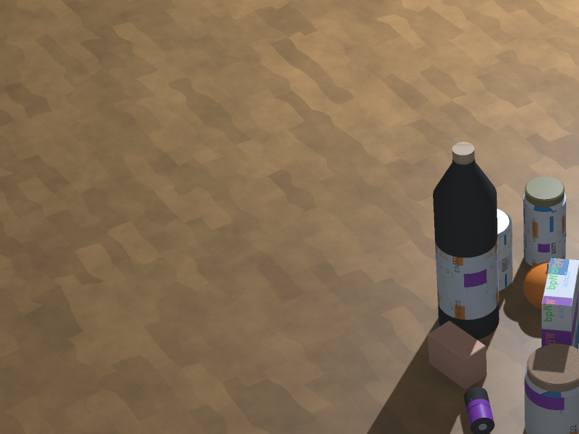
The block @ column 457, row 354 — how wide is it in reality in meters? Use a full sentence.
The width across the block @ column 457, row 354 works out to 0.07 m.

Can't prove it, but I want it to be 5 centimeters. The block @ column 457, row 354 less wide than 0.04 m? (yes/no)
no

